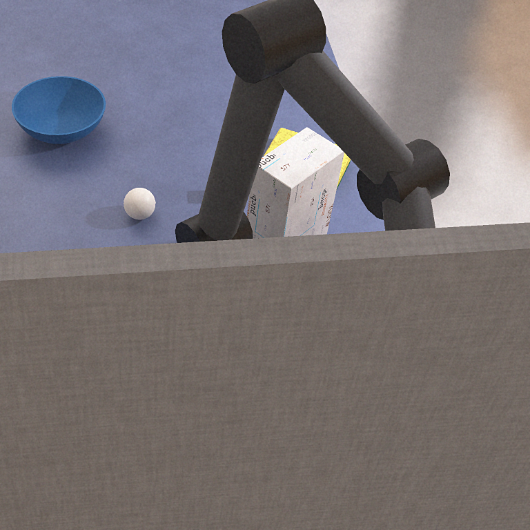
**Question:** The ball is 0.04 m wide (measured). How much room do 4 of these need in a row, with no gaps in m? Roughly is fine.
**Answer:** 0.16 m

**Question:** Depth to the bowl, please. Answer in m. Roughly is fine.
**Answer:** 1.33 m

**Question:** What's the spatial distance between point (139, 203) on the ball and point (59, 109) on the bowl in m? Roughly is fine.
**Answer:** 0.26 m

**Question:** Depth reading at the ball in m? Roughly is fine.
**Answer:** 1.16 m

